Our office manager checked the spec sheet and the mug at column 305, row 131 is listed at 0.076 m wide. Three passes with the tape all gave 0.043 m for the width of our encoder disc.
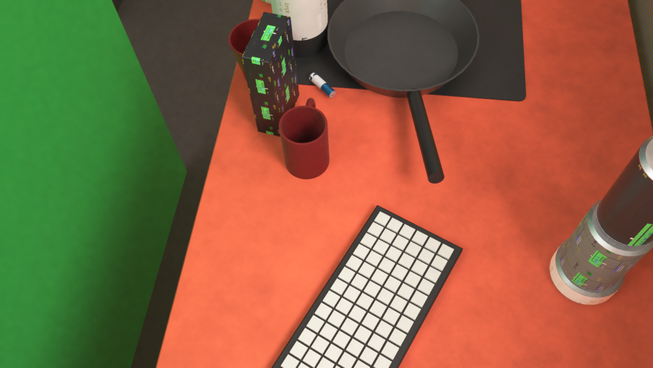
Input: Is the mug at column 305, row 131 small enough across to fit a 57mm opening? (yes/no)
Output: no
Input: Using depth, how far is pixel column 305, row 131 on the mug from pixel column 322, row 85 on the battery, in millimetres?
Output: 124mm
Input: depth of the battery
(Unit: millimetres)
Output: 1123mm
